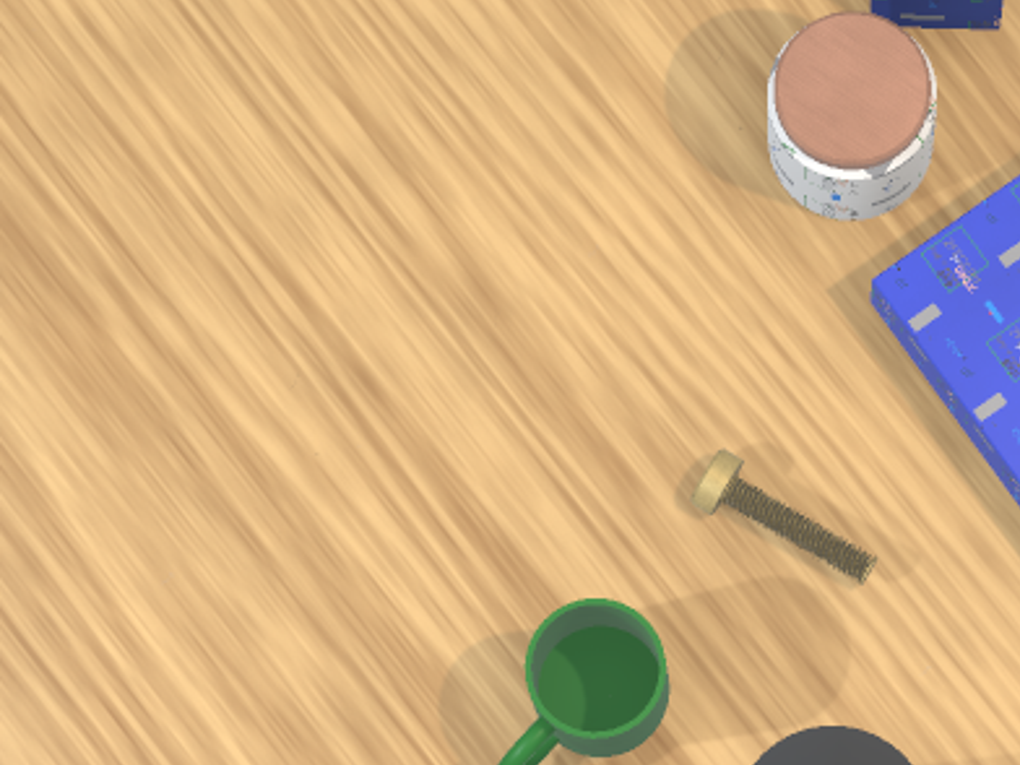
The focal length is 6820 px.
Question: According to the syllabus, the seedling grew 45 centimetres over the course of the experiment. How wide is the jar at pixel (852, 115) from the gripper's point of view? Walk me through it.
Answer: Depth ≈ 314.2 cm
Edges: (768, 115), (935, 115)
Size in pixels = 935 - 768 = 167 px
Real size = depth * size in pixels / focal length = 314.2 * 167 / 6820 = 7.7 cm
